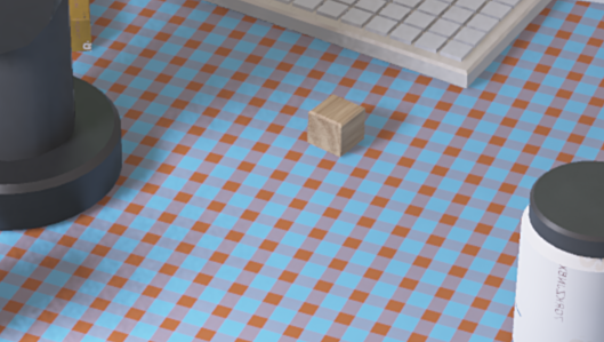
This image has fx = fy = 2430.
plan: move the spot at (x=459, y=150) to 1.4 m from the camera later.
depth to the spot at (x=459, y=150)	1.54 m
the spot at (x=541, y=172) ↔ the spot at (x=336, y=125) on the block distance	0.13 m
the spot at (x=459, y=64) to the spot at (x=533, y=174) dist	0.11 m
